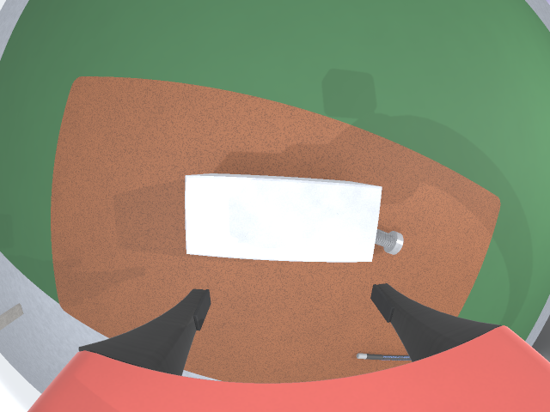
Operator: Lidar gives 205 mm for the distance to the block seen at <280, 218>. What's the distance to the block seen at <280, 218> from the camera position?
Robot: 205 mm
